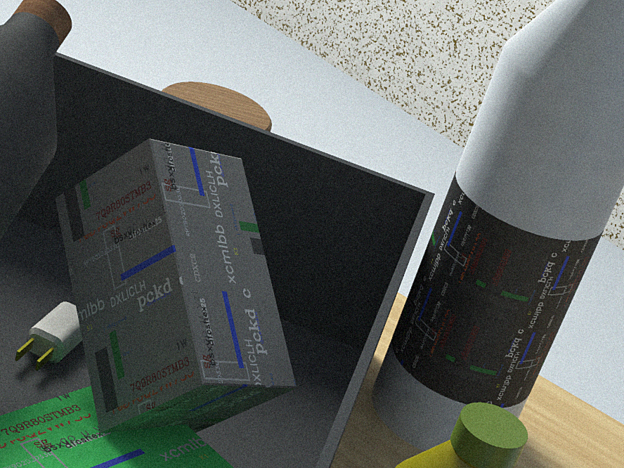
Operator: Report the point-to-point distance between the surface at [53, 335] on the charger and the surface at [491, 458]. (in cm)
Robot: around 29.4 centimeters
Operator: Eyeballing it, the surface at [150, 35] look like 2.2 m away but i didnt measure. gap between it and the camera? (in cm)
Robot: around 355.5 centimeters
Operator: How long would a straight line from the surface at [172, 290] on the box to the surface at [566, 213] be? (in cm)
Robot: around 22.1 centimeters
